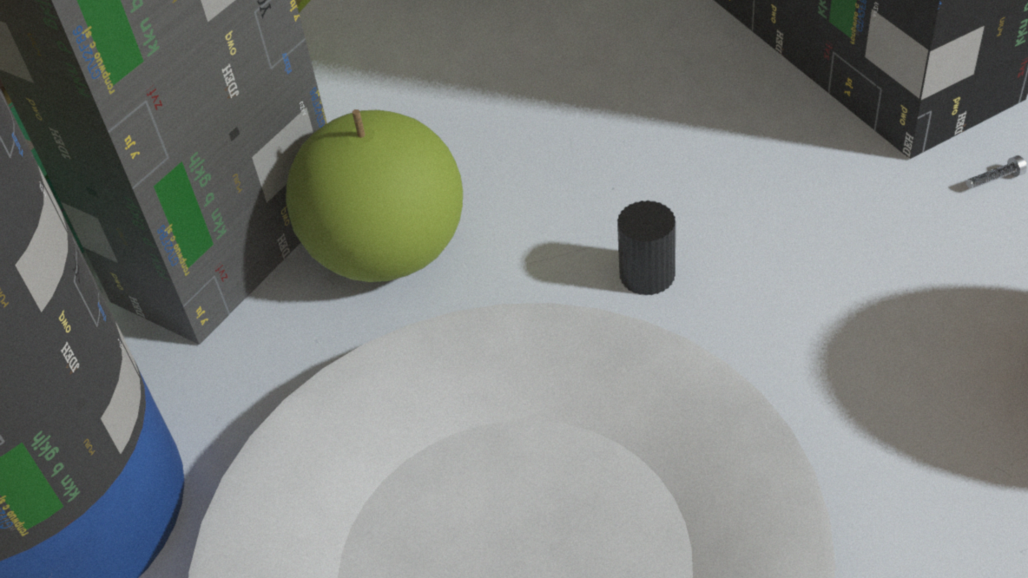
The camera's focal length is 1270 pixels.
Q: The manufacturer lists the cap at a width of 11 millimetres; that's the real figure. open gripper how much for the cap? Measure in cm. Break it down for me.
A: True size ≈ 1.1 cm (as stated)
Answer: 1.1 cm
